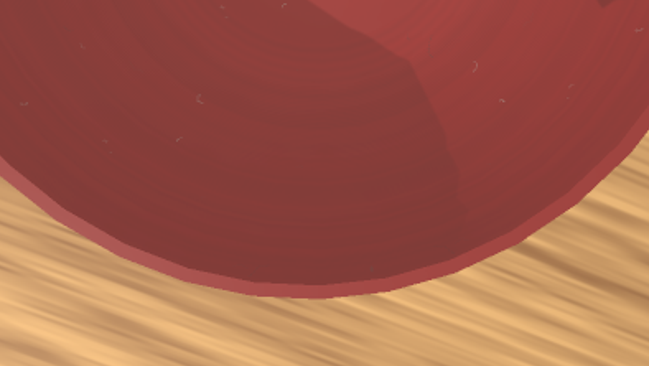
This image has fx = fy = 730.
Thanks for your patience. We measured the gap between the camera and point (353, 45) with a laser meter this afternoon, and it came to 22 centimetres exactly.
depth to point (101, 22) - 20.7 centimetres.
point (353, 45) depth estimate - 22 centimetres.
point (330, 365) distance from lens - 25.6 centimetres.
